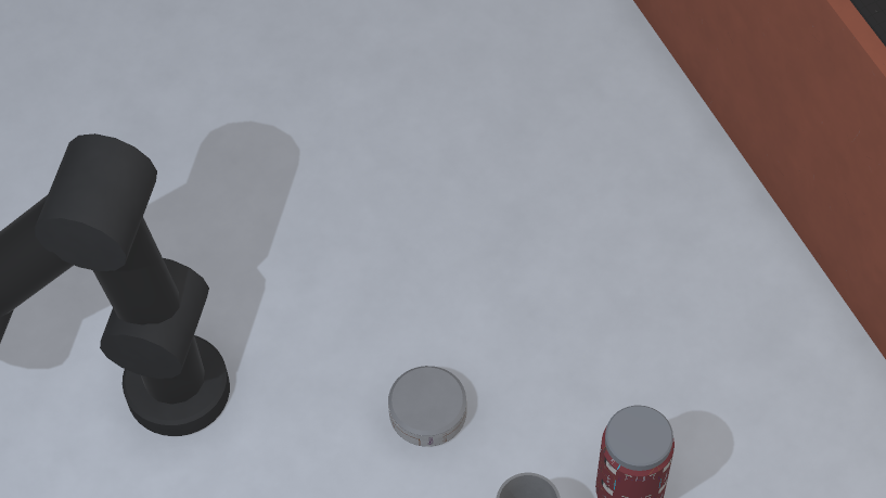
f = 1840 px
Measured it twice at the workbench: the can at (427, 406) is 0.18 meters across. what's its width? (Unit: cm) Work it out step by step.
Actual size ≈ 18.0 cm (from the question)
No estimate is needed, so the answer is 18.0 cm.
